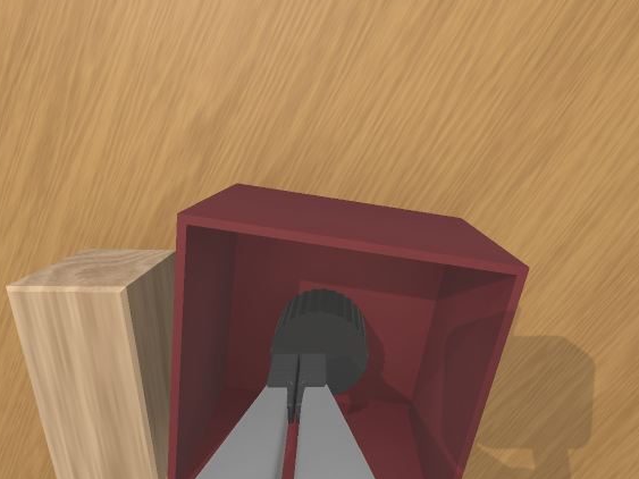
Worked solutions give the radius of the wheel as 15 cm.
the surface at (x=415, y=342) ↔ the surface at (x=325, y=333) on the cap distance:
5 cm
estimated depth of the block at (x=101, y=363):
15 cm
